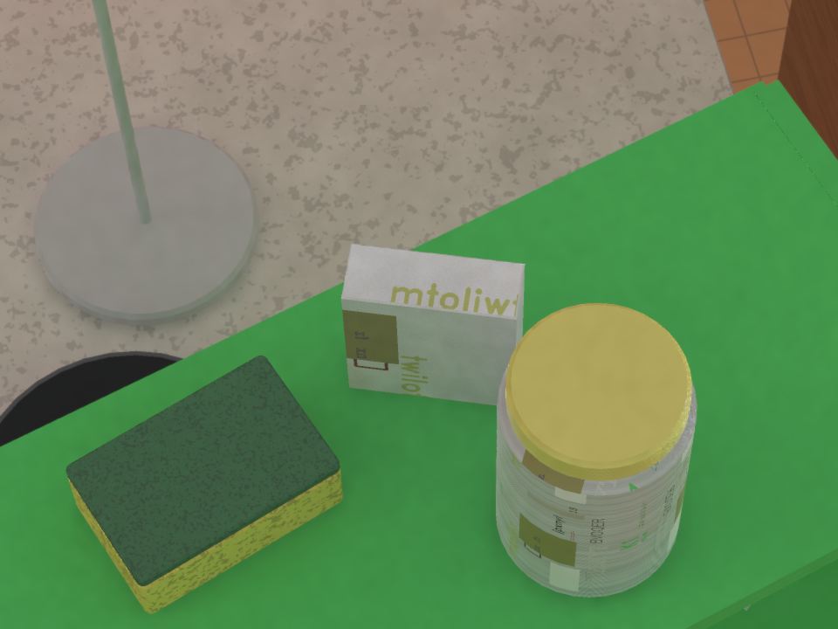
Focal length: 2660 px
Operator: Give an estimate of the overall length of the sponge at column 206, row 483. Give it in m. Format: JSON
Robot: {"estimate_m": 0.103}
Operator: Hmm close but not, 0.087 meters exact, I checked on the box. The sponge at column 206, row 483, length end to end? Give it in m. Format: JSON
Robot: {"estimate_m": 0.087}
